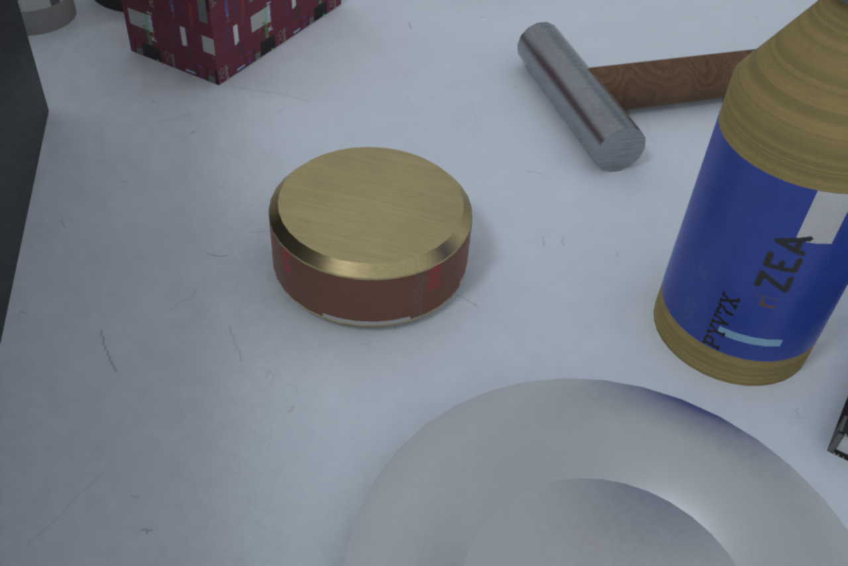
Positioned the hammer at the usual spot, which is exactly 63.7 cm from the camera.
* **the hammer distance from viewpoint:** 63.7 cm
